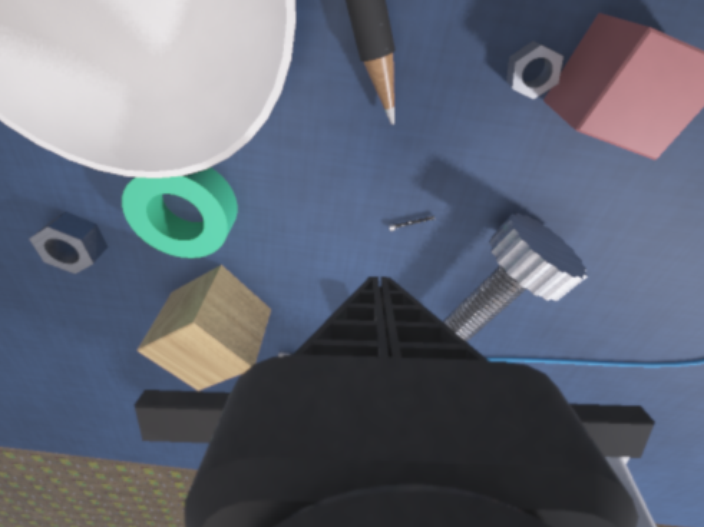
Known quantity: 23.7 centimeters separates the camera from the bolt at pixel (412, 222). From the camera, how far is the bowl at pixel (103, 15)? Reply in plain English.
That's 16.8 centimeters.
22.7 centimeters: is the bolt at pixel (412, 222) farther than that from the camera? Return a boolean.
true
